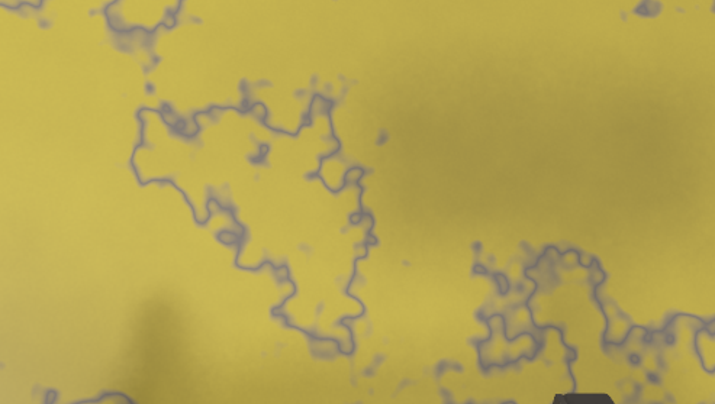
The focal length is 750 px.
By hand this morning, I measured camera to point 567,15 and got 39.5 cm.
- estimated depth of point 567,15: 39.5 cm
